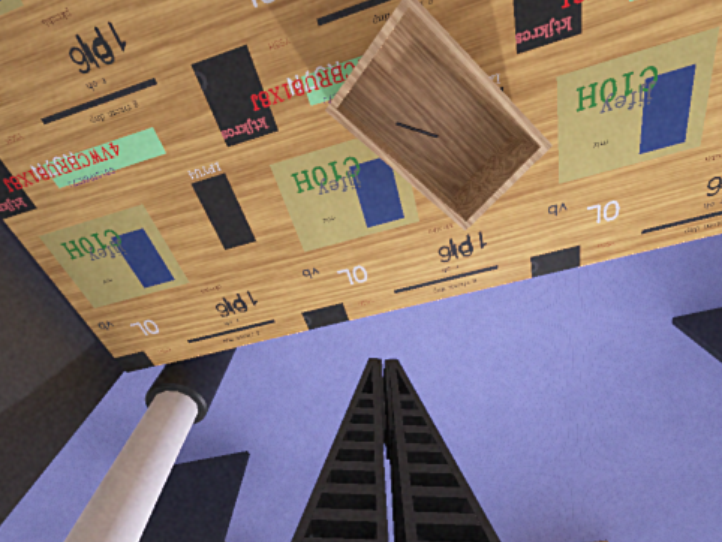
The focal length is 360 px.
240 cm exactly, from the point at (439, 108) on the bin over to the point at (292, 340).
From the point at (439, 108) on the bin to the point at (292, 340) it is 240 cm.
